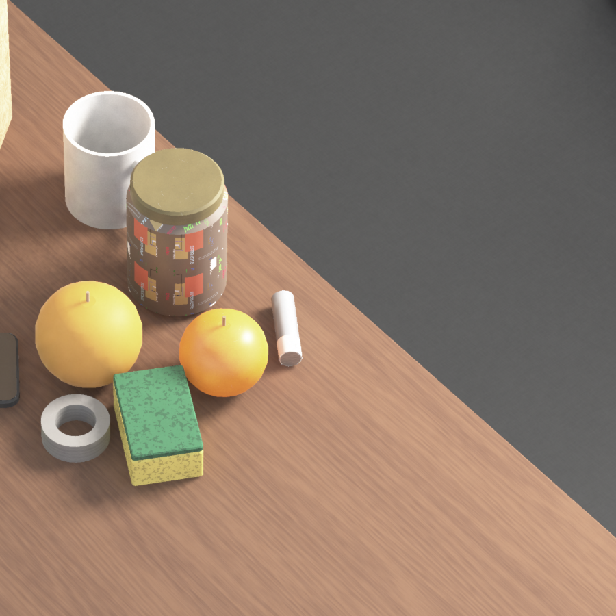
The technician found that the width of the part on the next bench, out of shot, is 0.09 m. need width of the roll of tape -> Edge to edge, the roll of tape spans 0.05 m.
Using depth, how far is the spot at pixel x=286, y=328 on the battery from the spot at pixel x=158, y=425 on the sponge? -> From the spot at pixel x=286, y=328 on the battery to the spot at pixel x=158, y=425 on the sponge it is 0.15 m.
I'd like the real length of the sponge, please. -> The span of the sponge along its longest direction is 0.09 m.
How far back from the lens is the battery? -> The z-distance from the camera to the battery is 2.82 m.
